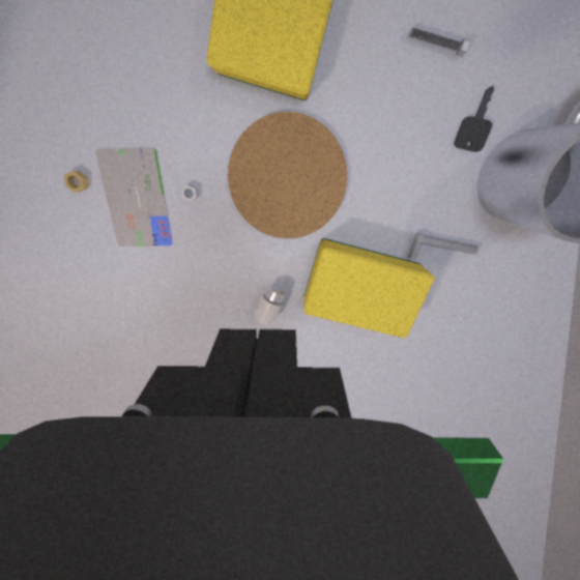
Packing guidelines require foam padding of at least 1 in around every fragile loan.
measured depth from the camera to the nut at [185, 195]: 10.9 in
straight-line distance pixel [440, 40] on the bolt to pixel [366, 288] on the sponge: 7.4 in
